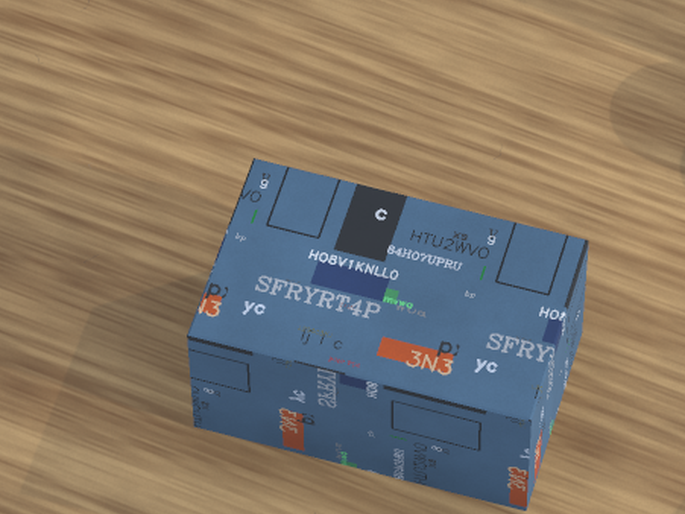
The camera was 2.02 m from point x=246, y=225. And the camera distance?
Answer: 2.02 m
